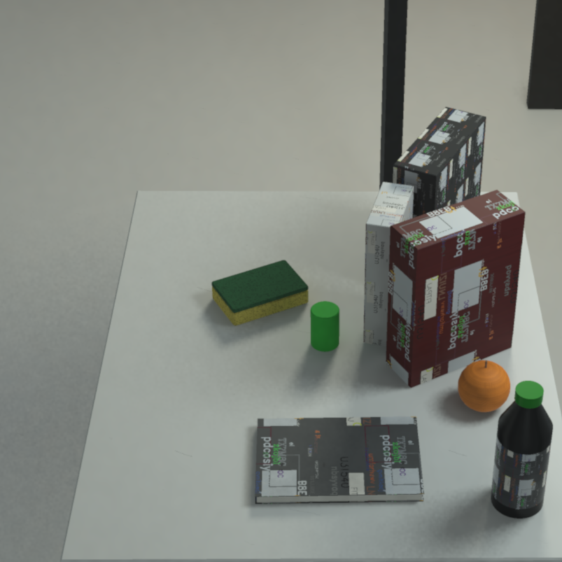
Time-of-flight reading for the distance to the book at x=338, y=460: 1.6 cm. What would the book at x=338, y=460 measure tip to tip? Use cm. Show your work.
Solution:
1.6 cm can't be right, so I'll go by the picture.
Depth ≈ 159.2 cm
Edges: (256, 461), (420, 459)
Size in the image = √((420 − 256)² + (461 − 459)²) = 164 px
Focal length ≈ 1390 px
True size = depth × size in the image ÷ focal length = 159.2 × 164 ÷ 1390 = 18.8 cm
